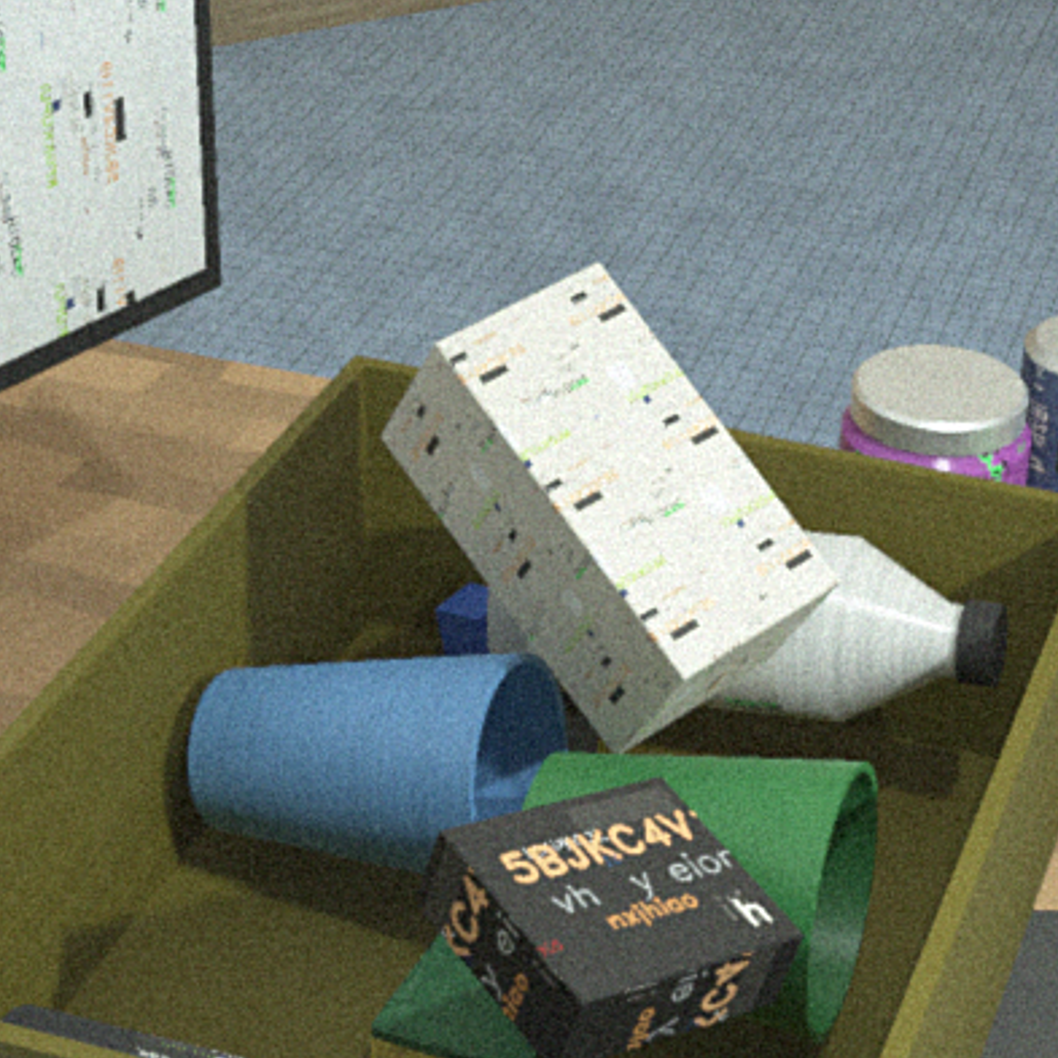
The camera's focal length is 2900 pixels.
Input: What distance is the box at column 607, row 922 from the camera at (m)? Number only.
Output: 0.835
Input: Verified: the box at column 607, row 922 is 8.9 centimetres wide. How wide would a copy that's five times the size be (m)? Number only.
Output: 0.445
